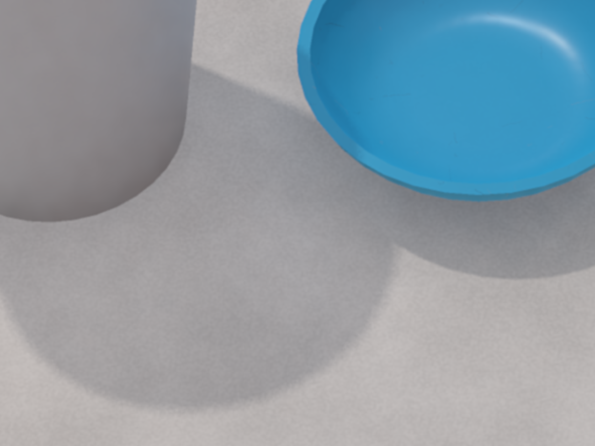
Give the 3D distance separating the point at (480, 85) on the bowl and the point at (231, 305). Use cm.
~8 centimetres
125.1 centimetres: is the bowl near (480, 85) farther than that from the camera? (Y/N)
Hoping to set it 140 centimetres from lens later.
N.
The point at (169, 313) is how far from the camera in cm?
Roughly 72 centimetres.
